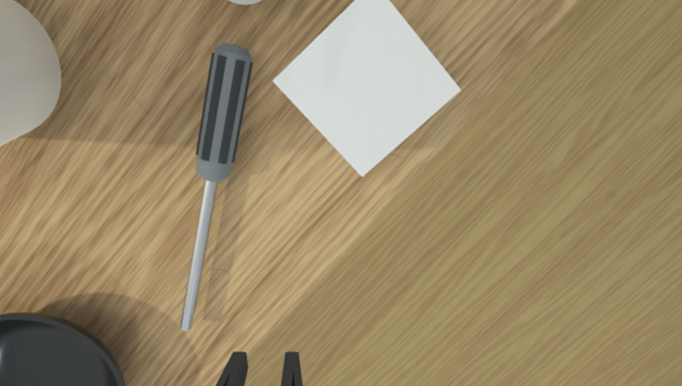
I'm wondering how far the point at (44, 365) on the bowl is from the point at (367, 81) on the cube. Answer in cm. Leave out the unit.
23
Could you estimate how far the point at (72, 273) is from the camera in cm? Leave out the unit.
23
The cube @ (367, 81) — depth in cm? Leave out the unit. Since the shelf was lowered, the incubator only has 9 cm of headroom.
16
